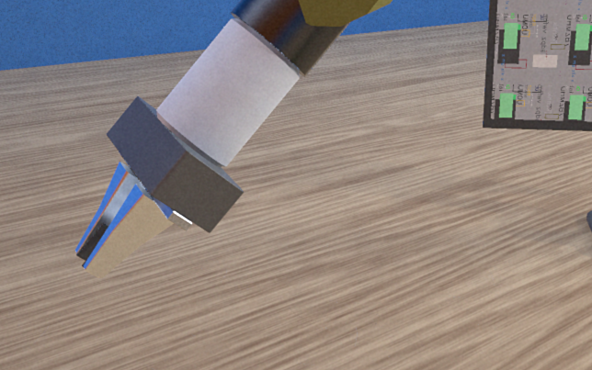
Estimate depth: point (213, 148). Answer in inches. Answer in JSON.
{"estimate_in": 20}
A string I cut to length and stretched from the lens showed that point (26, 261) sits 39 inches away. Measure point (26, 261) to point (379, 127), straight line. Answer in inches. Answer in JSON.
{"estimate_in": 33}
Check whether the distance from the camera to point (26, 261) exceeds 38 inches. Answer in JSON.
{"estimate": true}
